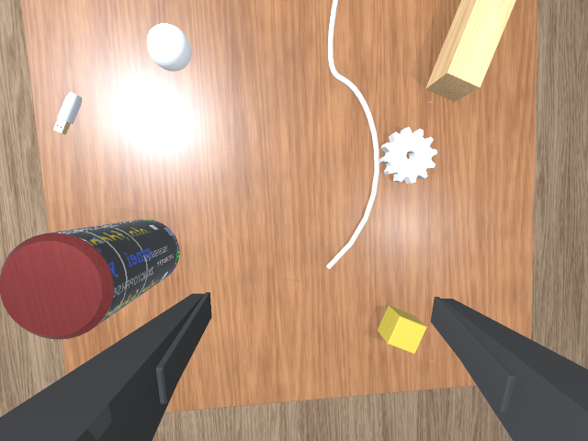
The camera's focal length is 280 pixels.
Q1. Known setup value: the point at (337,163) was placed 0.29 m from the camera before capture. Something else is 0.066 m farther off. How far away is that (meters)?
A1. 0.356 m

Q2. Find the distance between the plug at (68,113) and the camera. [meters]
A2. approx. 0.261 m

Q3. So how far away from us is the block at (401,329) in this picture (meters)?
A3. approx. 0.276 m

